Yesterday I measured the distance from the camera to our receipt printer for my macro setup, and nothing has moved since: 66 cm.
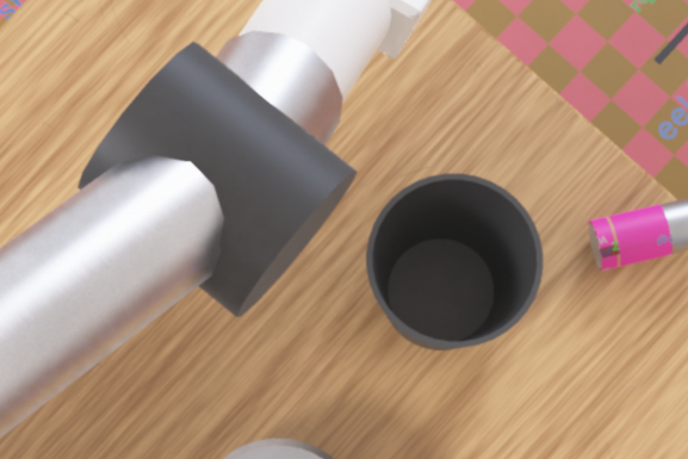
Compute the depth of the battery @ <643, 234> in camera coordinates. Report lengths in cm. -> 173
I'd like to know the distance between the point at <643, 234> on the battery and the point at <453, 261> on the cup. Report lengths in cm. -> 10
